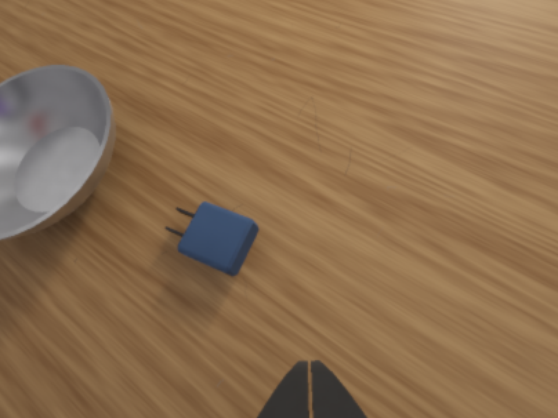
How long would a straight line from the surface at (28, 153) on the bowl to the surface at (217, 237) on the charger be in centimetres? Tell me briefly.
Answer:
Straight line: 17.3 cm.
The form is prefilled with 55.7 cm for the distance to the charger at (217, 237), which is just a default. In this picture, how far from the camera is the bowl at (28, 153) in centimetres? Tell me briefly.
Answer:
28.8 cm from the camera.
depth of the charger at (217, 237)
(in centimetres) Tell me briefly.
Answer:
About 21.4 cm from the camera.
